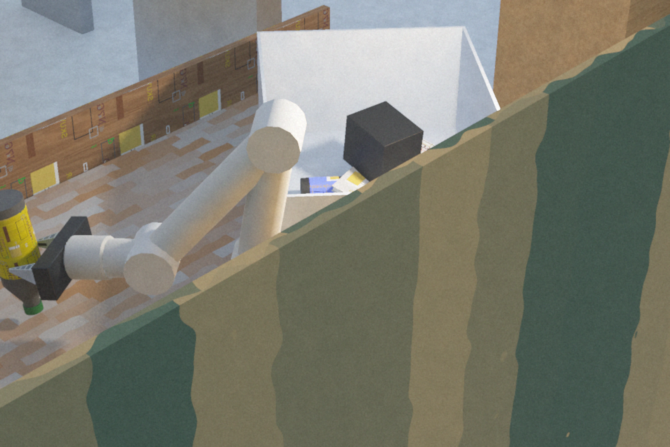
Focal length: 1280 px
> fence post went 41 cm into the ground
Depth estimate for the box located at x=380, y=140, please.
The camera is 222 cm from the box located at x=380, y=140.
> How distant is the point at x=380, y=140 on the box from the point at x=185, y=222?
About 50 cm.
